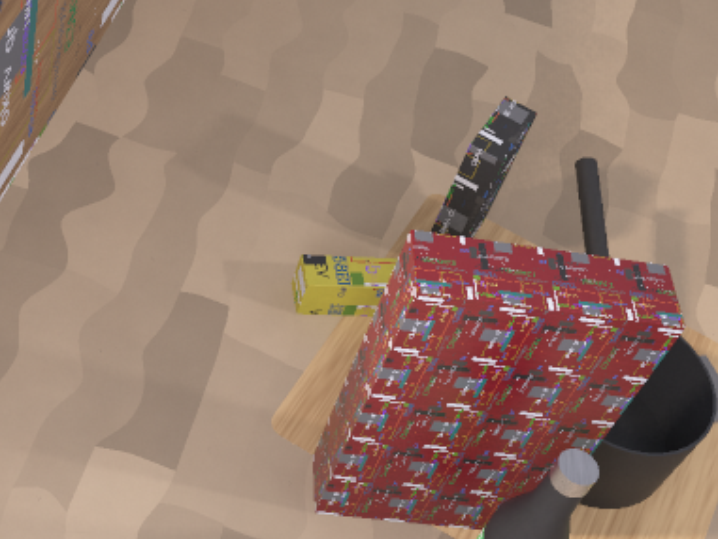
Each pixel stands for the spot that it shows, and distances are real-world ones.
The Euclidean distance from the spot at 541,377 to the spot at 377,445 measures 14.7 centimeters.
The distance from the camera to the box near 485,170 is 121.6 centimeters.
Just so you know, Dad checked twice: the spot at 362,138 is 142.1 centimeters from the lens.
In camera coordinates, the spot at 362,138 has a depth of 142.1 centimeters.
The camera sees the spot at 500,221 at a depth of 139 centimeters.
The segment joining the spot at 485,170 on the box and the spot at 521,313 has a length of 34.5 centimeters.
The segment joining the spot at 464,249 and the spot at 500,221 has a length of 49 centimeters.
